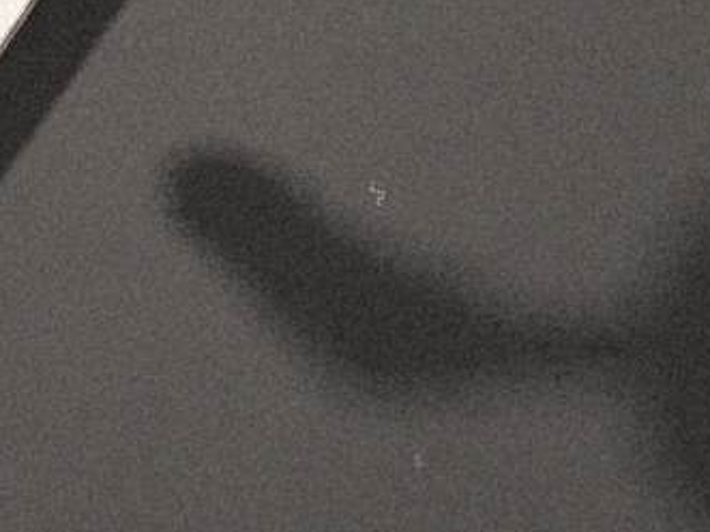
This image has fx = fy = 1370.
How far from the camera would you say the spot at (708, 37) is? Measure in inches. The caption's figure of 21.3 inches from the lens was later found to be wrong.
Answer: 7.9 inches
